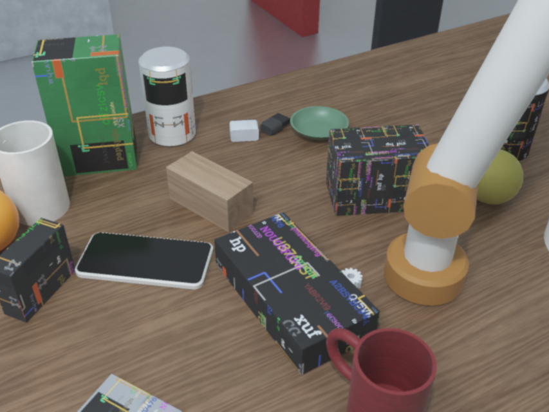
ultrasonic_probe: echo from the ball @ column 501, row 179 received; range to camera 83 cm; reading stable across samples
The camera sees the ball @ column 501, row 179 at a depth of 83 cm.
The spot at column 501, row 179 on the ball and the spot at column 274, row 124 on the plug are 35 cm apart.
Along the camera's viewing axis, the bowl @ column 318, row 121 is 103 cm out.
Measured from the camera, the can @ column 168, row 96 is 92 cm away.
